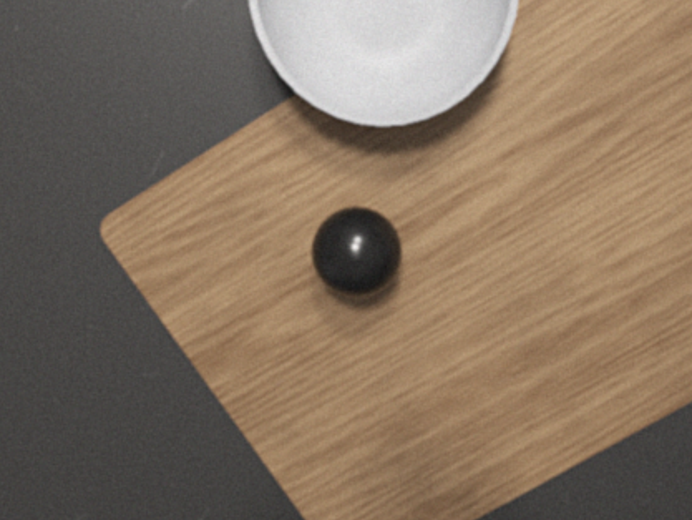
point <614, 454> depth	409mm
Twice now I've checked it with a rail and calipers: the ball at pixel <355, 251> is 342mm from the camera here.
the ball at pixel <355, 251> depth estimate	342mm
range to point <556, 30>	360mm
